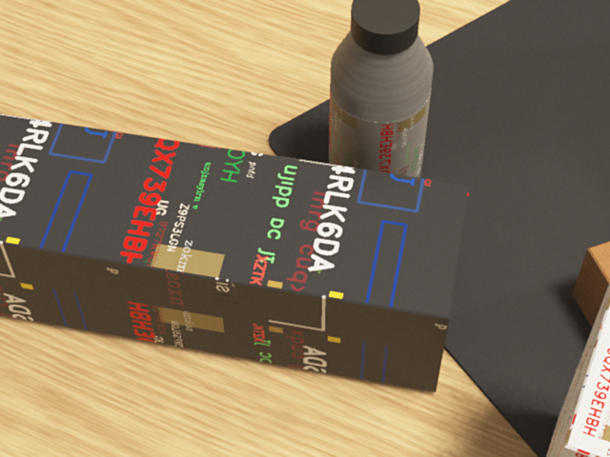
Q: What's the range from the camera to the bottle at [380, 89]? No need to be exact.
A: roughly 0.54 metres
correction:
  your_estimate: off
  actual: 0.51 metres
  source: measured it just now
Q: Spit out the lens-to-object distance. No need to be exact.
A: 0.51 metres
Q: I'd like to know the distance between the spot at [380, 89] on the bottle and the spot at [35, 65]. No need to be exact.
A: roughly 0.22 metres
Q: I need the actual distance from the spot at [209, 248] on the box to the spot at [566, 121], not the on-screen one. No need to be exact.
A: roughly 0.22 metres
